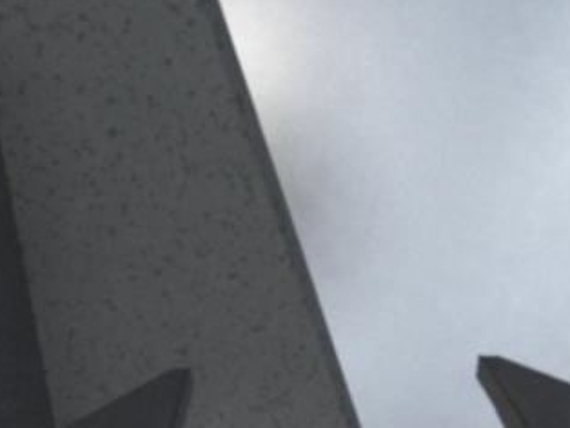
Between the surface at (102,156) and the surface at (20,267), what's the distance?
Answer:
0.037 m.
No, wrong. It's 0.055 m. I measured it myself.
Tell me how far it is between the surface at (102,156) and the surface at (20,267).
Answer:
0.055 m.
